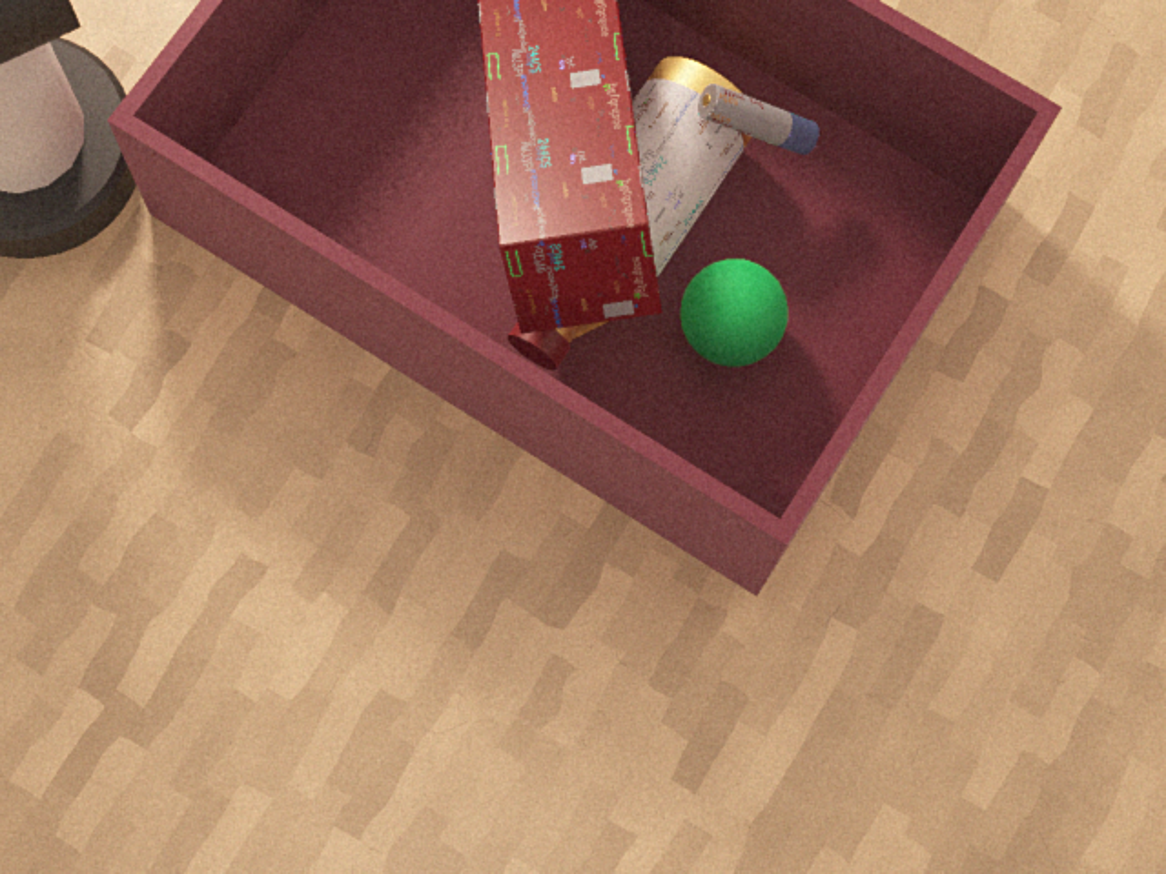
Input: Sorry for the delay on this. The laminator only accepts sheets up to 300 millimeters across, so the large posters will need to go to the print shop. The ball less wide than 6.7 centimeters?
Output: Yes
